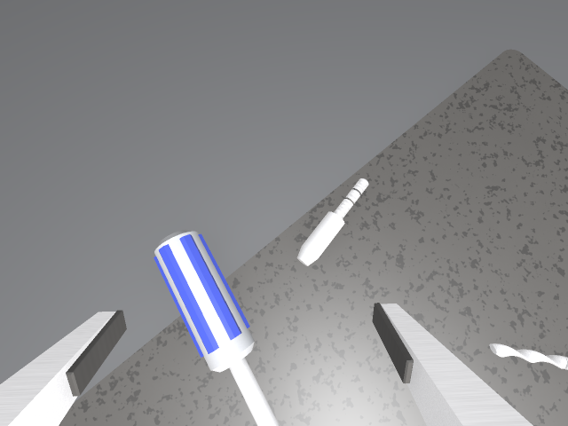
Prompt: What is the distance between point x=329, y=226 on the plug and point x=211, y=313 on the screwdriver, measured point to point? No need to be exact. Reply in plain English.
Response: approx 8 cm

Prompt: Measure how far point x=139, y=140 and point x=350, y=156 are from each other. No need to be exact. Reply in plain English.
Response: roughly 14 cm

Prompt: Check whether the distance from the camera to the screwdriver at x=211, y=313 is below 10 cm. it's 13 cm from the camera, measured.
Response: Nope.

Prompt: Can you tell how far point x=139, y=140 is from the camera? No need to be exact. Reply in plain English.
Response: 18 cm.

